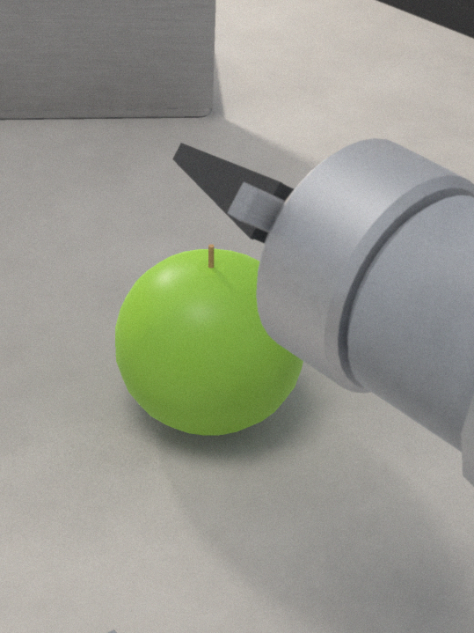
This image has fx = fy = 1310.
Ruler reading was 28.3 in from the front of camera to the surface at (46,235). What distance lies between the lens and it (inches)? 28.3
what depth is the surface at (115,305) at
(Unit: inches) 26.1
